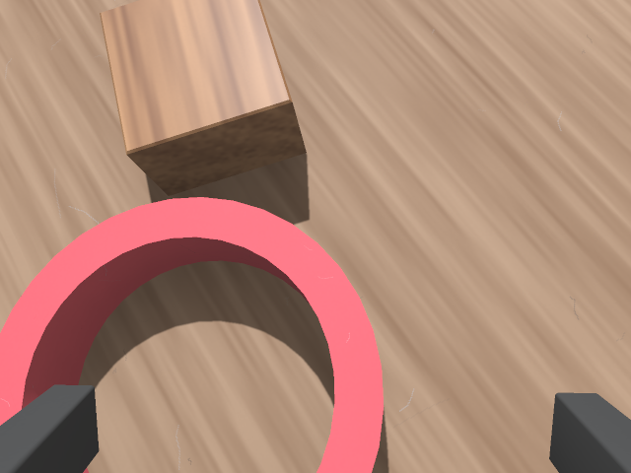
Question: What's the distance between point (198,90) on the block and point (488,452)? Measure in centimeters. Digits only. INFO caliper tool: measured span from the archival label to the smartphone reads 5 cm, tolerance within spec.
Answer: 12

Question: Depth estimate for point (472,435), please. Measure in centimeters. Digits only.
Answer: 13

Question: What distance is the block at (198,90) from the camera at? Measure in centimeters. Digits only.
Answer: 14

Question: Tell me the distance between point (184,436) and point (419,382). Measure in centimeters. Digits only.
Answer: 7

